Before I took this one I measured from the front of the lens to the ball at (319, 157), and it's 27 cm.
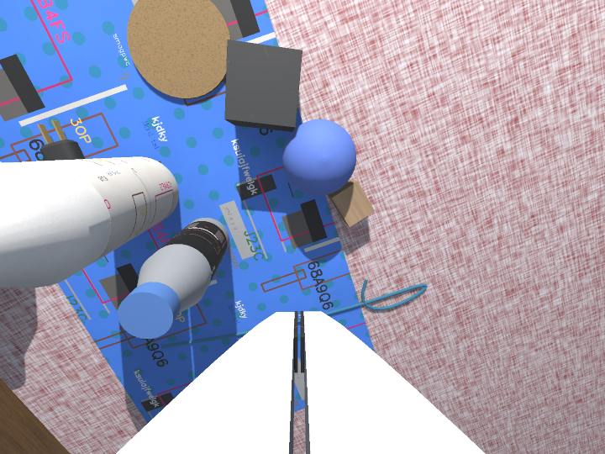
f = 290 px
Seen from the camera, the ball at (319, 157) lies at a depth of 27 cm.
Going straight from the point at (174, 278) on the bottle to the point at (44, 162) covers 11.2 cm.
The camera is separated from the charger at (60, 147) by 30 cm.
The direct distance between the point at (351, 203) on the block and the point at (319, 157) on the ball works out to 8.5 cm.
